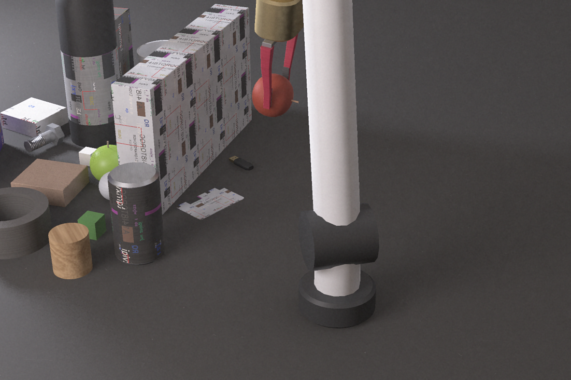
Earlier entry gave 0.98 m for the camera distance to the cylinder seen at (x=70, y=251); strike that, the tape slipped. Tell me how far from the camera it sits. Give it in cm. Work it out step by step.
Real size ≈ 5.0 cm
Edge pixels: (51, 253), (90, 248)
Size in the image = √((90 - 51)² + (253 - 248)²) = 39 px
Focal length ≈ 1060 px
Depth = focal length × real size / size in the image = 1060 × 5.0 / 39 = 135.9 cm
